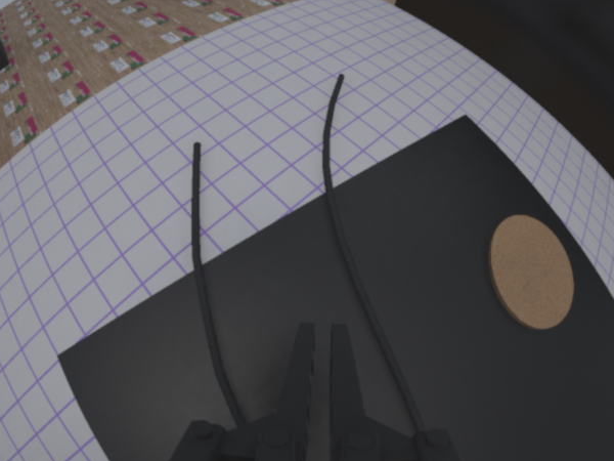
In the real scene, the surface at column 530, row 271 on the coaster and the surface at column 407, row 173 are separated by 4.8in, point to point.
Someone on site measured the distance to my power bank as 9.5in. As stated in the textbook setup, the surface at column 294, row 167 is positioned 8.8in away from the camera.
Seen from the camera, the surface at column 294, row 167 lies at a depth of 8.8in.
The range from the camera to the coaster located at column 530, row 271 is 8in.
